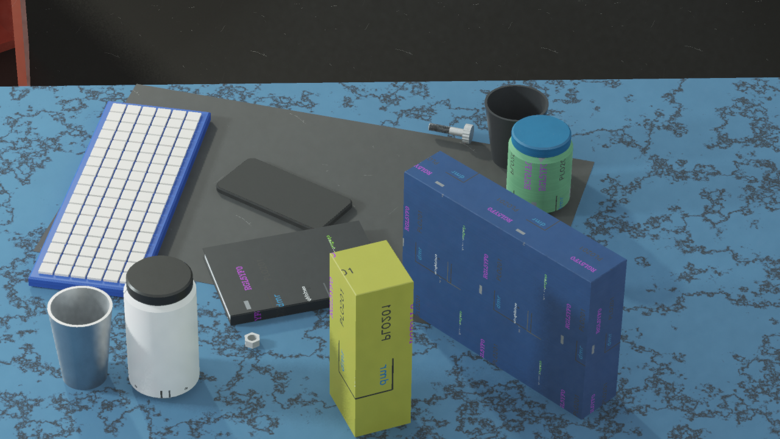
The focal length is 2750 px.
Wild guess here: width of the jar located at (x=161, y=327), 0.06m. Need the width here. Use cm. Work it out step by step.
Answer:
Distance ~ 293.5 cm
Endpoints: (125, 328), (197, 325)
Apparent size = sqrt((197 - 125)**2 + (328 - 325)**2) = 72 px
Real size = distance * apparent size / focal length = 293.5 * 72 / 2750 = 7.7 cm
